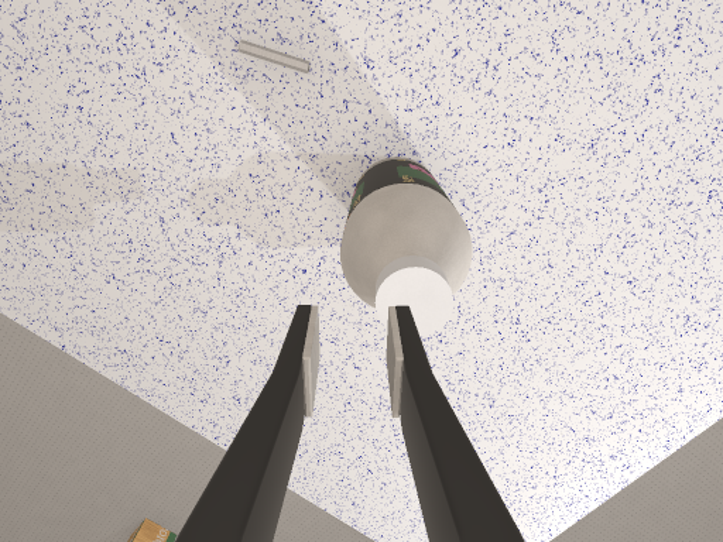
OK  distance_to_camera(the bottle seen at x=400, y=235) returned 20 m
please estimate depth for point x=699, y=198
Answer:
Around 33.6 centimeters
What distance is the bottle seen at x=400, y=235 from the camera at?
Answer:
About 19.5 centimeters, going by the photo. Is 20 m a typo?
